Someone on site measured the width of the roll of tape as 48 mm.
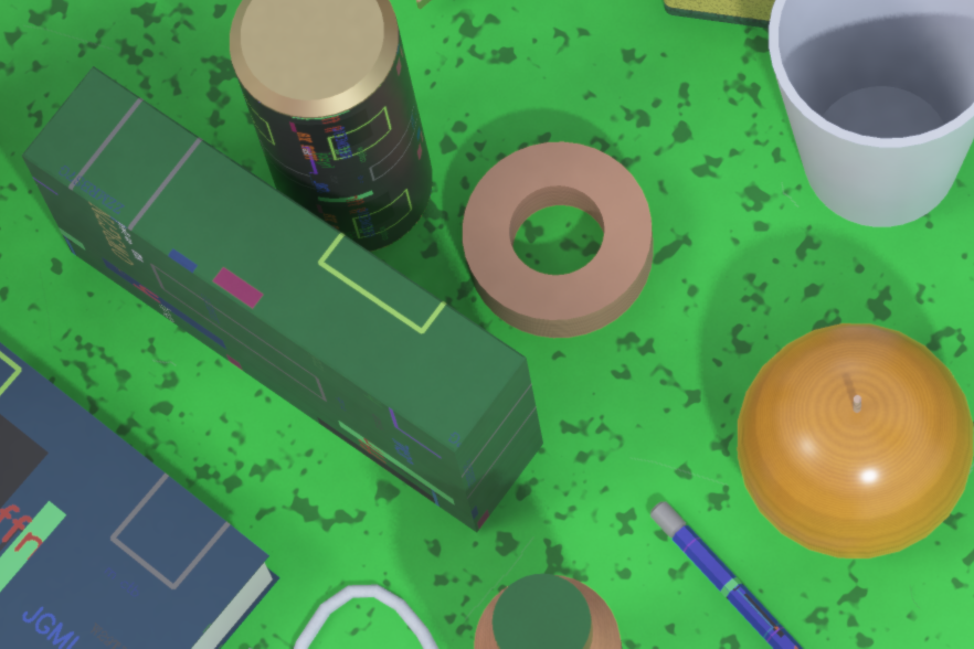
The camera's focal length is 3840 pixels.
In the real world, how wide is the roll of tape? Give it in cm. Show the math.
True span ≈ 4.8 cm (as stated)
So the width is 4.8 cm.
